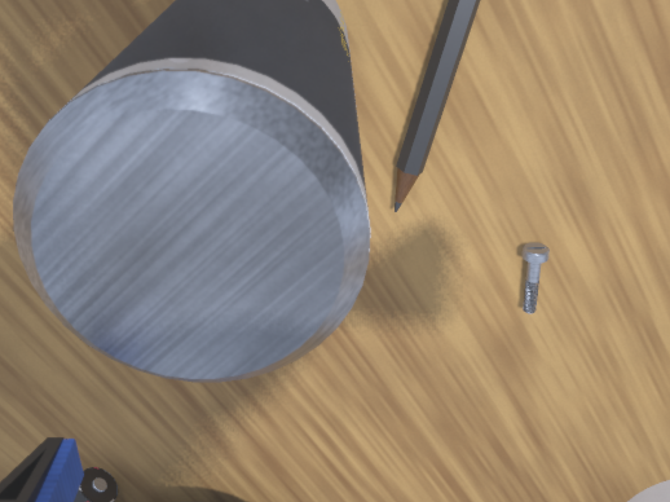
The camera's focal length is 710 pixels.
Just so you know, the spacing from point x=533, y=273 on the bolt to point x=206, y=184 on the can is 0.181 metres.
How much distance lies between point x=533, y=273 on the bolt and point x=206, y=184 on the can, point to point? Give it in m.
0.181 metres.
